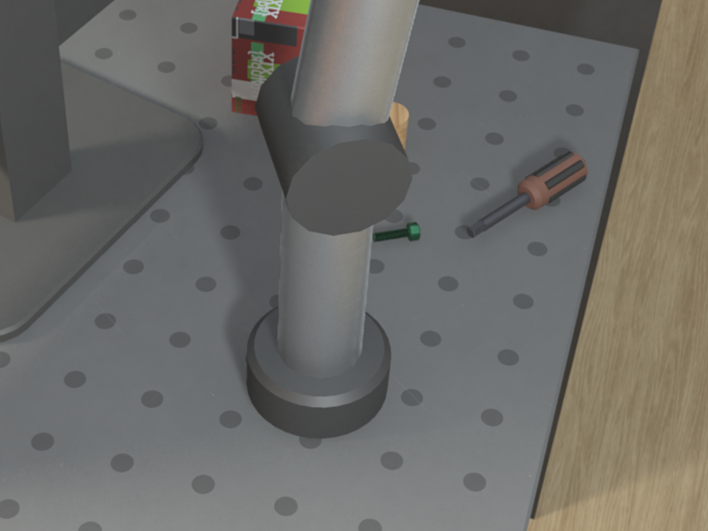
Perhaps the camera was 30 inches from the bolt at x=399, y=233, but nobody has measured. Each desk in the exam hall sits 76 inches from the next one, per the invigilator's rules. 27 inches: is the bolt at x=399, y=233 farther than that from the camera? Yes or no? yes
